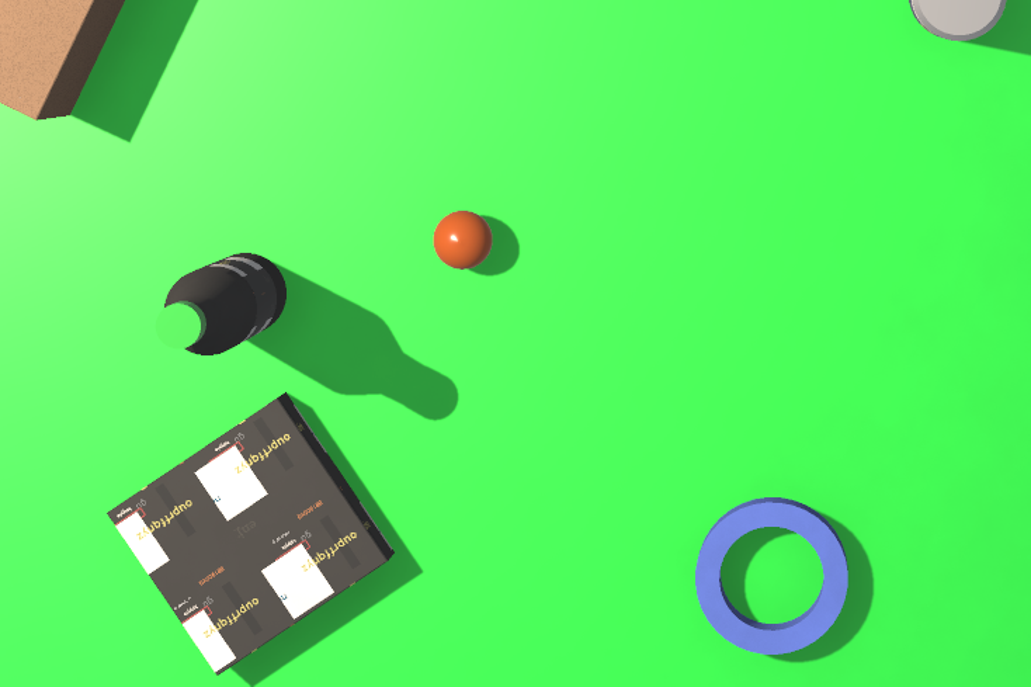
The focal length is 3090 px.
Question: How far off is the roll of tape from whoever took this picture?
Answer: Approximately 7.4ft.

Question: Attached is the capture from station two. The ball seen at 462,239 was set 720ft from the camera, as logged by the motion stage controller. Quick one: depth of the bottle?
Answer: Around 6.9ft.

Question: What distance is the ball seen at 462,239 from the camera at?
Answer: About 7.3ft, going by the photo. Is 720ft a typo?

